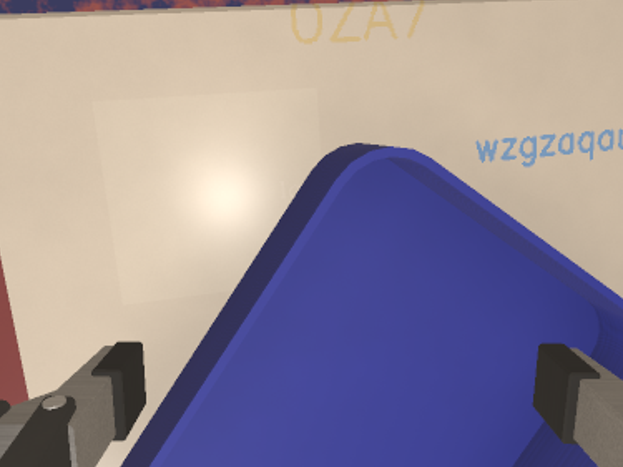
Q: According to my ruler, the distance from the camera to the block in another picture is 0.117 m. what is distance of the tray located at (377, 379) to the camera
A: about 0.233 m
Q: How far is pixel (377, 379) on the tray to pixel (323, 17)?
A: about 0.156 m
